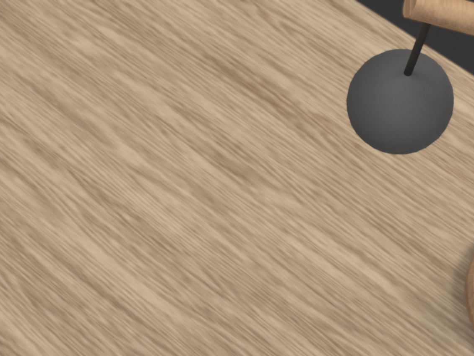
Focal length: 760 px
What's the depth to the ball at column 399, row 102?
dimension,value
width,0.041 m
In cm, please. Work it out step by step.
Actual size = 4.1 cm (as stated)
Edge pixels: (346, 101), (453, 101)
Size in pixels = 453 − 346 = 107 px
Depth = focal length × actual size ÷ size in pixels = 760 × 4.1 ÷ 107 = 29.1 cm
